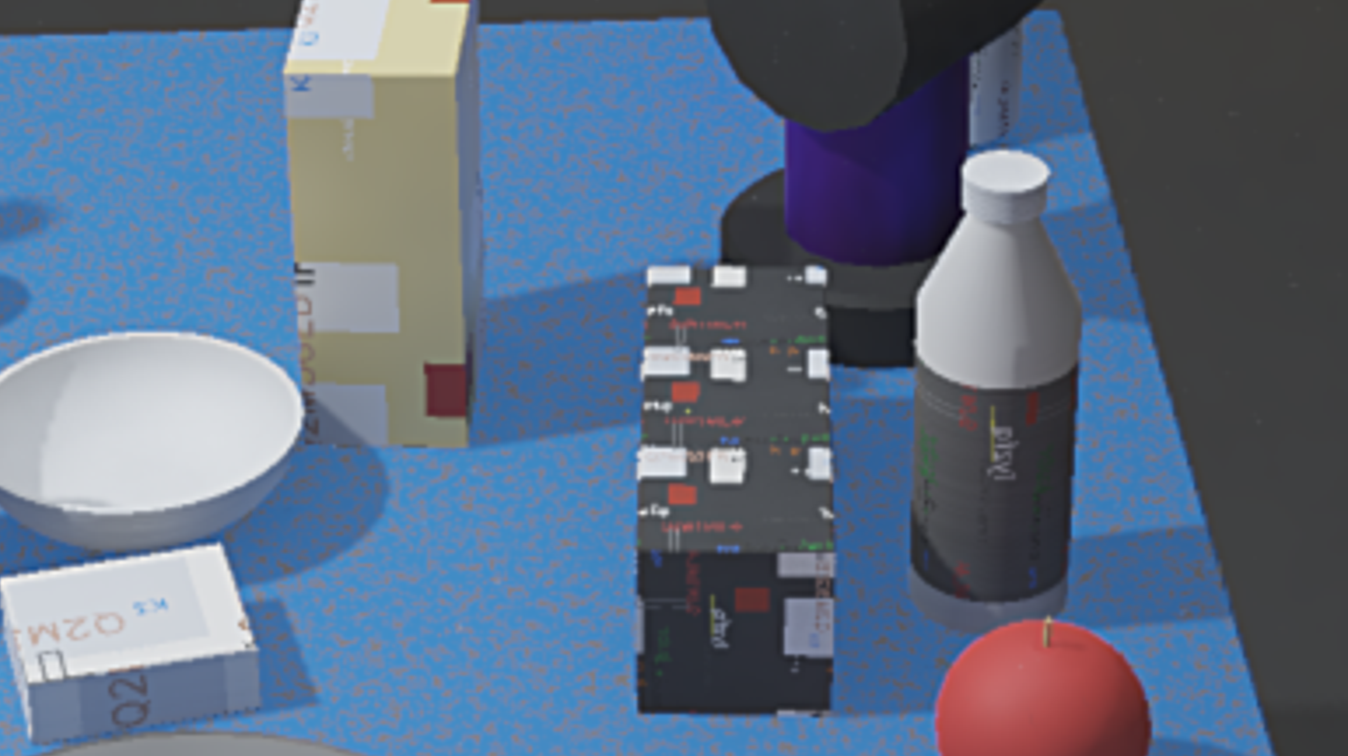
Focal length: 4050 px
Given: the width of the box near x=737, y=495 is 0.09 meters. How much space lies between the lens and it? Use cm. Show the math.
True span = 9.0 cm (given)
Edge pixels: (638, 491), (831, 491)
Apparent span = 831 - 638 = 193 px
Depth = focal length * true span / apparent span = 4050 * 9.0 / 193 = 188.9 cm
